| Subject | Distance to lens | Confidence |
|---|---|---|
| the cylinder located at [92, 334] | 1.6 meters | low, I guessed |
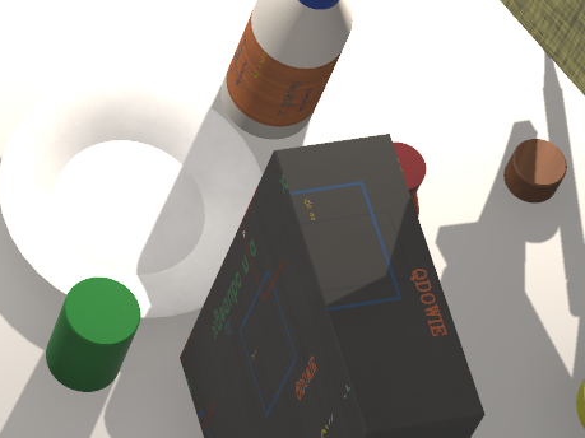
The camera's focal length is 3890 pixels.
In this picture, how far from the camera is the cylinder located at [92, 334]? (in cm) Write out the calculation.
Real size: about 4.2 cm
Endpoints: (57, 319), (128, 349)
Apparent size = sqrt((128 - 57)^2 + (349 - 319)^2) = 77 px
Distance = focal length * real size / apparent size = 3890 * 4.2 / 77 = 212.2 cm
